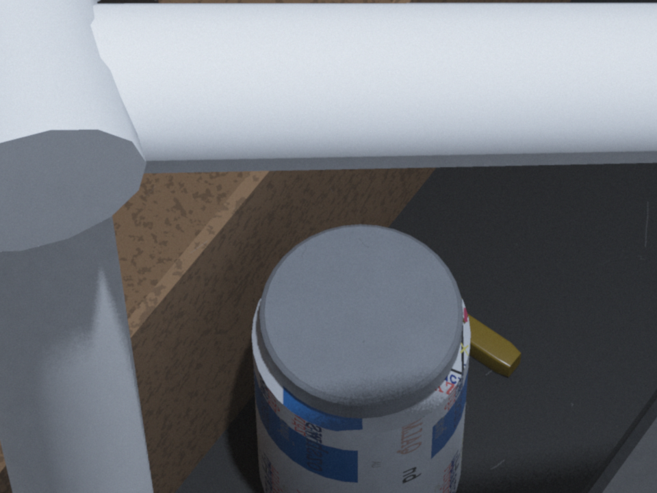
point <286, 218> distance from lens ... 134.8 centimetres.
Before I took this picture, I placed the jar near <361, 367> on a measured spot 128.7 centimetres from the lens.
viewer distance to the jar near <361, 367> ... 128.7 centimetres.
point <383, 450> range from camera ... 131.1 centimetres.
